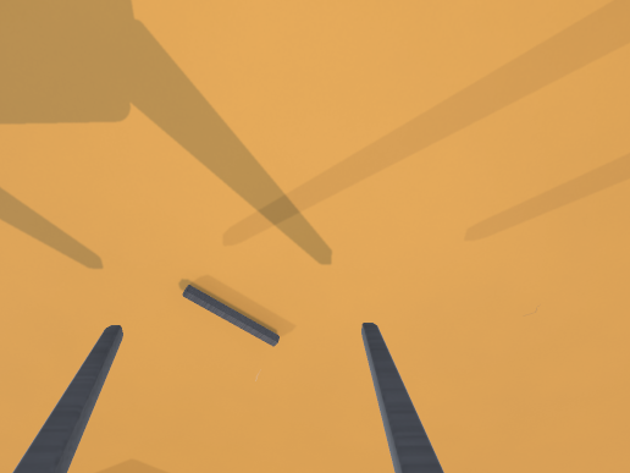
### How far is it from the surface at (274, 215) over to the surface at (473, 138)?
5.7 centimeters

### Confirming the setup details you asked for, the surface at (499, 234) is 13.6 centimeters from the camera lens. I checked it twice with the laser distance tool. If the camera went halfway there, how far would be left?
6.8 centimeters

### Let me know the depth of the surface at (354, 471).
18.4 centimeters

